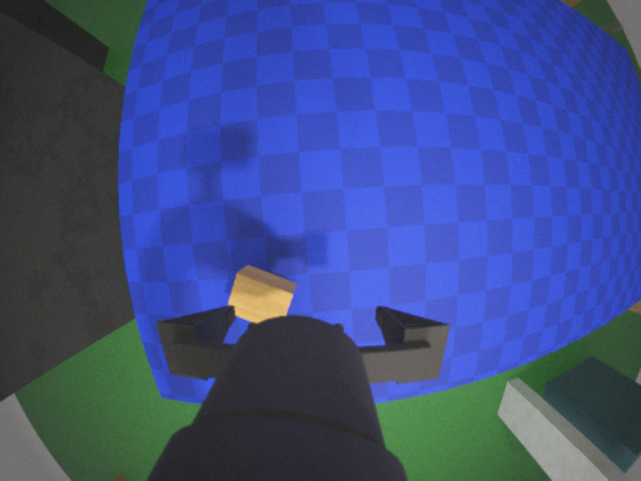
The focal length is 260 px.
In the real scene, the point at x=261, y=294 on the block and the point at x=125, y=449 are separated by 2624 mm, point to point.
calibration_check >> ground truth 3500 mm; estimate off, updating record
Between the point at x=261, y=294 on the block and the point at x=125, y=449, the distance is 3500 mm.
